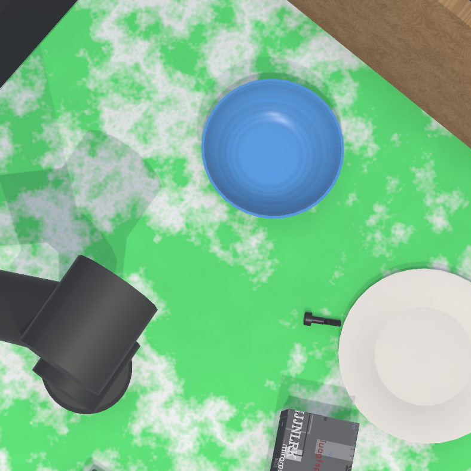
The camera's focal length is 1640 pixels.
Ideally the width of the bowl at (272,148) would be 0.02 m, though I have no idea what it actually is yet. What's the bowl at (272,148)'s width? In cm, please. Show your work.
Depth ≈ 183.6 cm
Endpoints: (201, 148), (343, 148)
Span in pixels = 343 − 201 = 142 px
Real span = depth × span in pixels ÷ focal length = 183.6 × 142 ÷ 1640 = 15.9 cm
